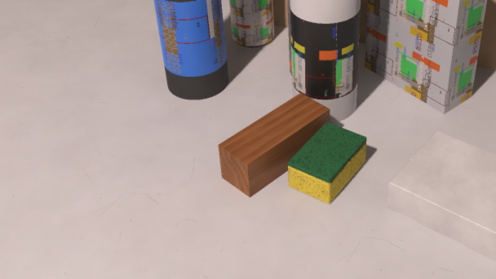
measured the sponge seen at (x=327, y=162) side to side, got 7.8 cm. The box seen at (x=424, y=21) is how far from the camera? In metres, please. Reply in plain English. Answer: Measured from the camera, the box seen at (x=424, y=21) is 1.037 m away.
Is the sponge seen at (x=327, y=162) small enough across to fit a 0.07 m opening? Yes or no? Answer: no
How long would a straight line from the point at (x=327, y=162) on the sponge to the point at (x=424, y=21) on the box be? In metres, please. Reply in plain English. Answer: In the real scene, the point at (x=327, y=162) on the sponge and the point at (x=424, y=21) on the box are separated by 0.269 m, point to point.
